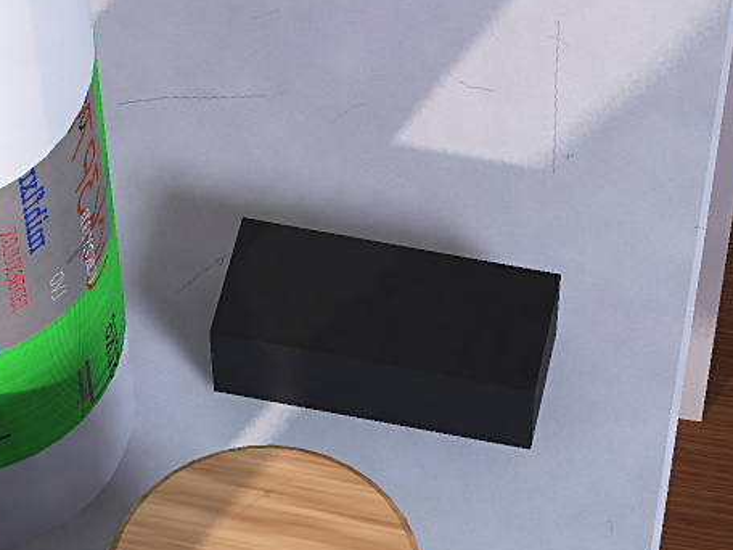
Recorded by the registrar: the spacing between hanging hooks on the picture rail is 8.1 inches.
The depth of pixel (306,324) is 35.3 inches.
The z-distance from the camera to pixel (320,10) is 39 inches.
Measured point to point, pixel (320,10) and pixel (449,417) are 5.7 inches apart.
